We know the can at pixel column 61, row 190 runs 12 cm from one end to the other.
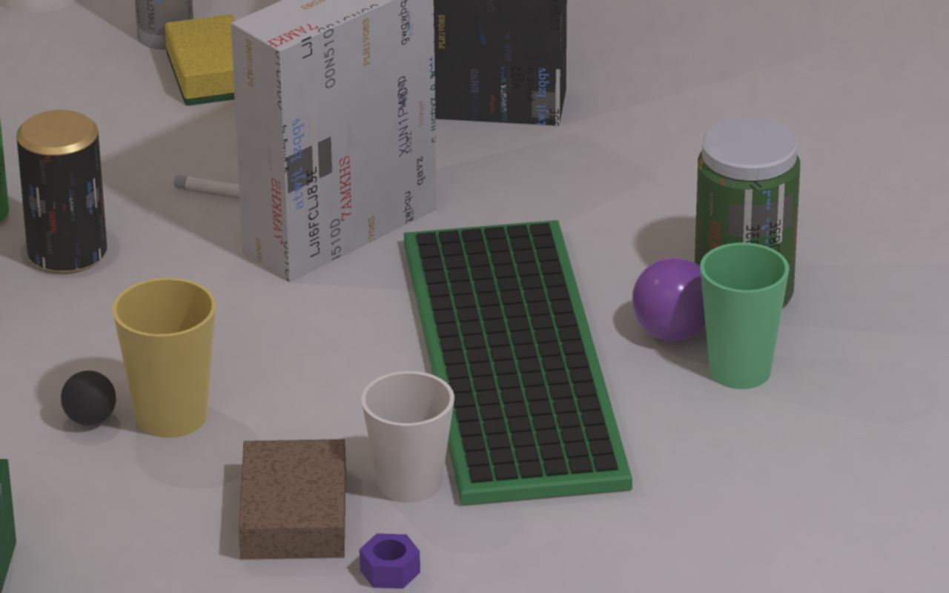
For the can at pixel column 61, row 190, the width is 6 cm.
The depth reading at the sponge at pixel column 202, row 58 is 288 cm.
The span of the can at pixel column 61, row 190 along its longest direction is 12 cm.
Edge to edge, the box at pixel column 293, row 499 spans 7 cm.
